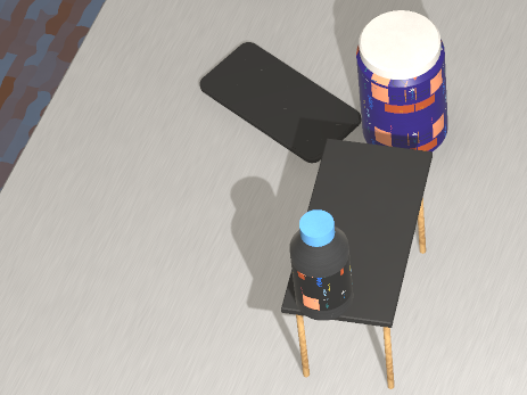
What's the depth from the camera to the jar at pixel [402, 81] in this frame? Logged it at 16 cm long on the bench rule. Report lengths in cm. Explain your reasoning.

Actual size ≈ 16.0 cm (as stated)
Edge pixels: (398, 10), (404, 147)
Size in the image = sqrt((404 - 398)^2 + (147 - 10)^2) = 137 px
Focal length ≈ 2810 px
Depth = focal length * actual size / size in the image = 2810 * 16.0 / 137 = 328.2 cm
